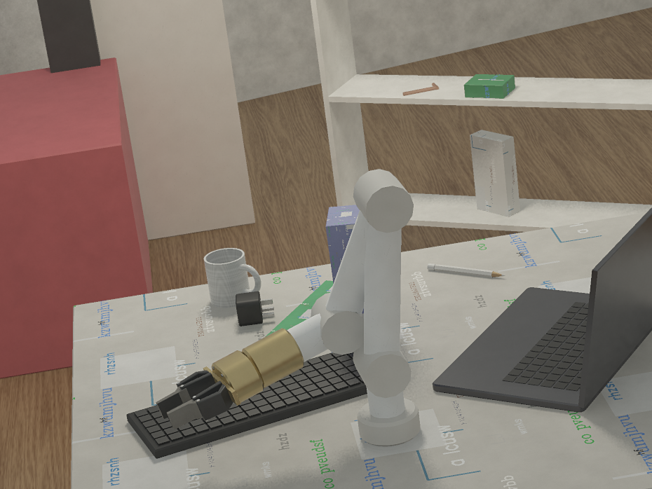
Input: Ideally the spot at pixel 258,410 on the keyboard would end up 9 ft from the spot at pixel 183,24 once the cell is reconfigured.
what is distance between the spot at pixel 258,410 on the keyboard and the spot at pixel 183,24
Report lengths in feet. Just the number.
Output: 8
